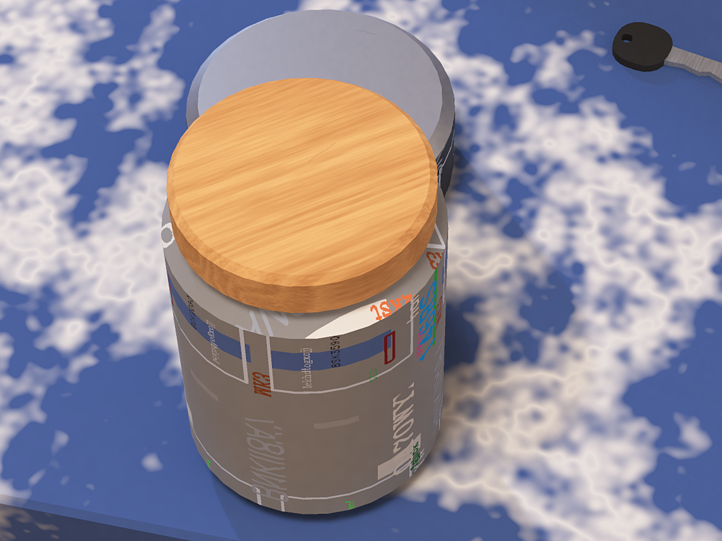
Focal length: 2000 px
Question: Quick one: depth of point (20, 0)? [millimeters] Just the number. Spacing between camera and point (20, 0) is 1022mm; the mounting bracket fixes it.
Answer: 1022

